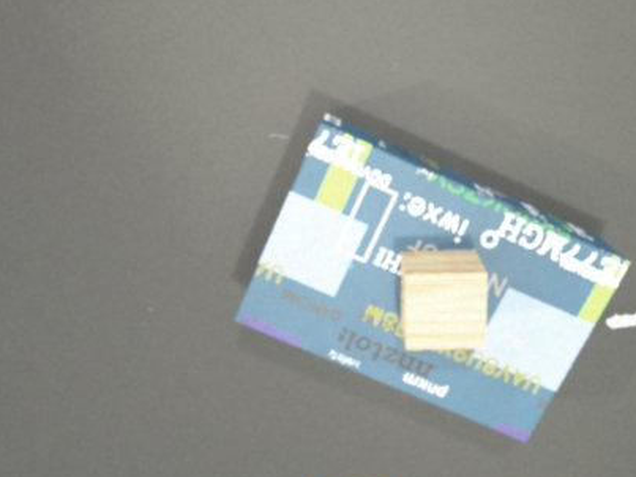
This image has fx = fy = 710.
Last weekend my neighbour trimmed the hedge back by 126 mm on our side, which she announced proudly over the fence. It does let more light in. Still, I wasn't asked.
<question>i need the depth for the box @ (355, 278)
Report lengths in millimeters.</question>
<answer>The depth is 380 mm.</answer>
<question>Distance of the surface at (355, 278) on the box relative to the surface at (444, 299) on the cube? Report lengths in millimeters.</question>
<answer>roughly 58 mm</answer>
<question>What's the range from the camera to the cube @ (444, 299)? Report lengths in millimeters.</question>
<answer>I'd say 339 mm.</answer>
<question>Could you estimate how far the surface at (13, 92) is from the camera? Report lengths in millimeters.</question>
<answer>414 mm, roughly.</answer>
